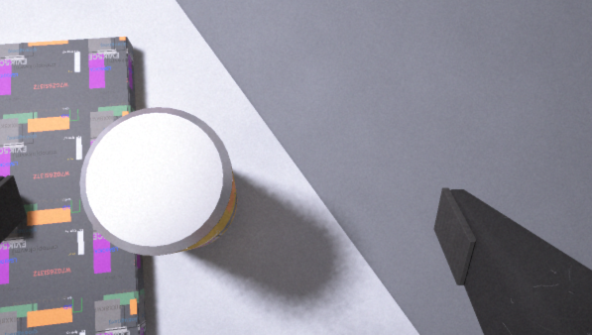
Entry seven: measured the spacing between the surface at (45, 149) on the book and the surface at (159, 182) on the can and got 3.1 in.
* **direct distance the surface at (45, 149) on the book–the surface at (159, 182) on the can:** 3.1 in.
